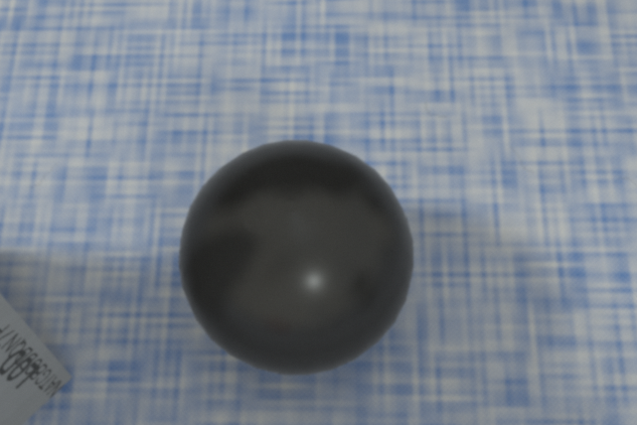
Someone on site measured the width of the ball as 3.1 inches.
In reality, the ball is 3.1 inches wide.
